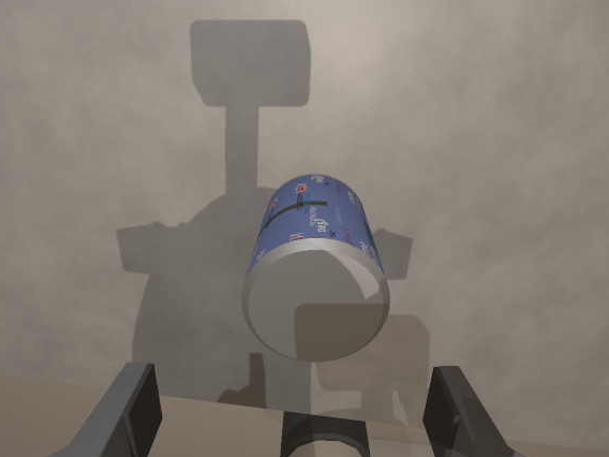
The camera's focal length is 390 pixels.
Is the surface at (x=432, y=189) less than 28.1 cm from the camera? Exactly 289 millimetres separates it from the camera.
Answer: no
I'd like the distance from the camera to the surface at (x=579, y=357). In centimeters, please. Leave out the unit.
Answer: 35.2
